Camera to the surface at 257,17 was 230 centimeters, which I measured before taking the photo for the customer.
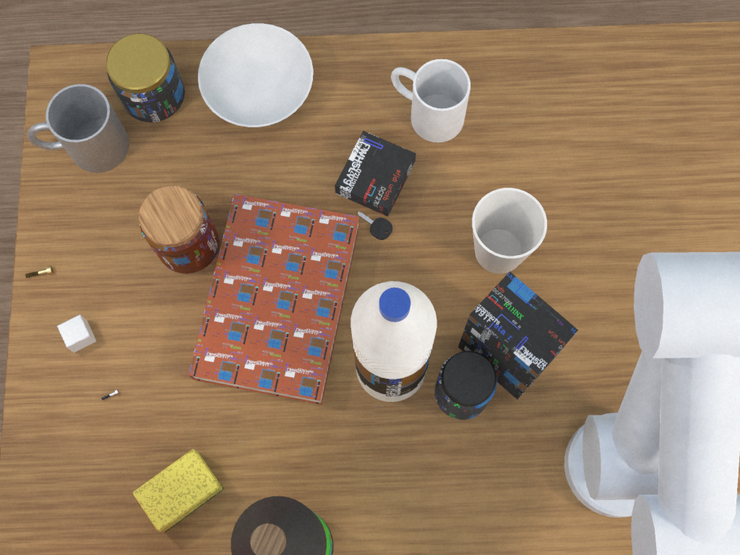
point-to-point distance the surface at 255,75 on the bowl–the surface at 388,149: 22.3 centimeters
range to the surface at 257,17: 230 centimeters
